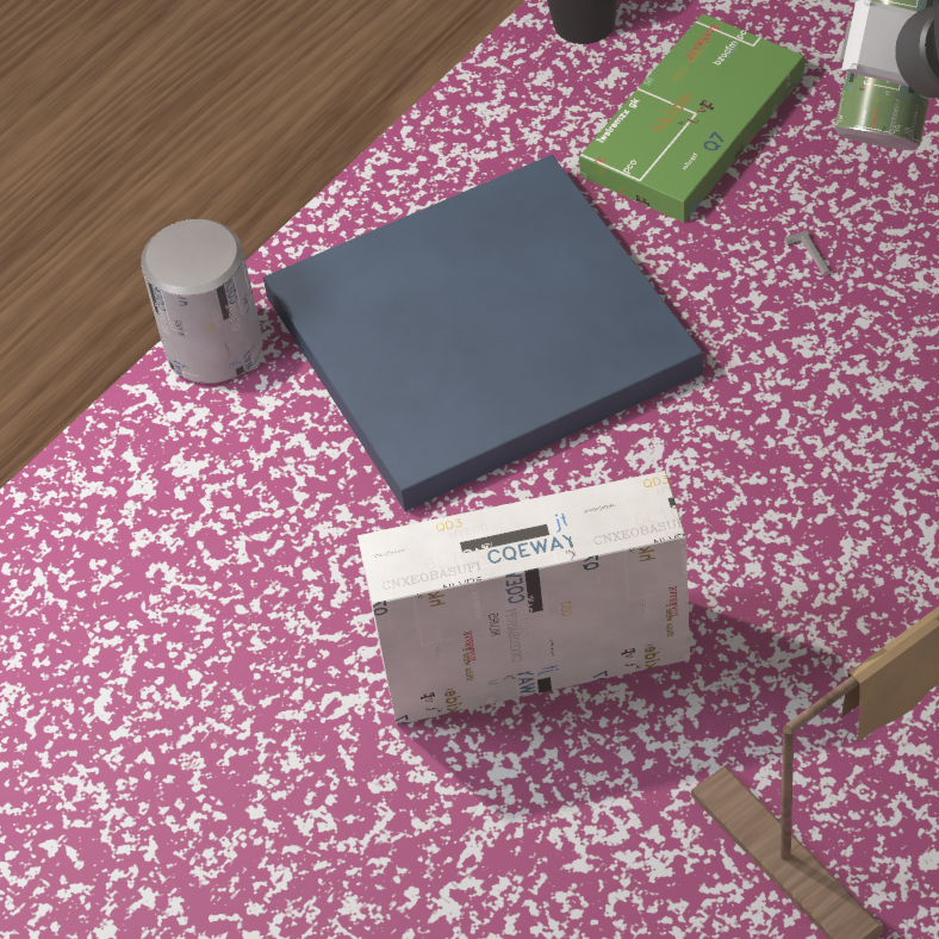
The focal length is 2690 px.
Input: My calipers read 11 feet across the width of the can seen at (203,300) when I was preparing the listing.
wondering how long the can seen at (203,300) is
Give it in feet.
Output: ~0.4 feet
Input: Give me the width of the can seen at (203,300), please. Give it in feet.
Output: That 11 feet doesn't fit this picture. I'd estimate 0.2 feet.
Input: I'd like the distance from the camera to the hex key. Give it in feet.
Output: ~6.9 feet
